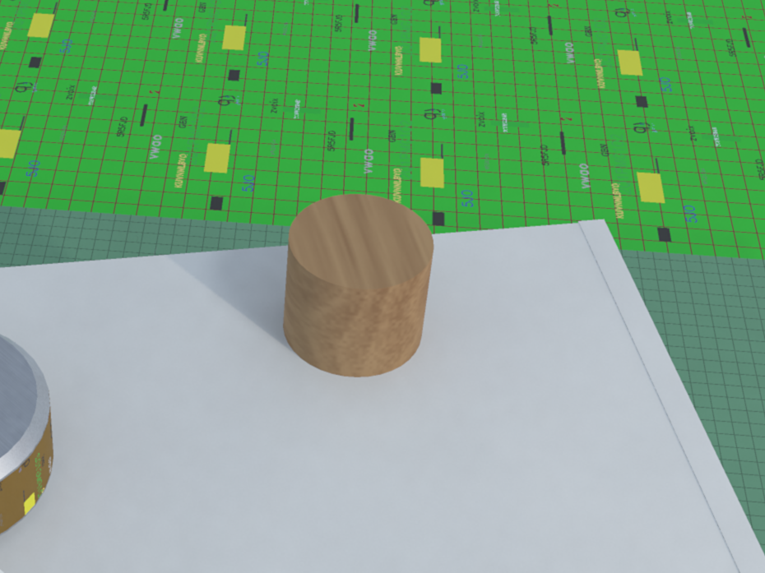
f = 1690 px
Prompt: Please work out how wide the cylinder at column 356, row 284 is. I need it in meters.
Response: 0.051

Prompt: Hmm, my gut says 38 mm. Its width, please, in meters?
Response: 0.051

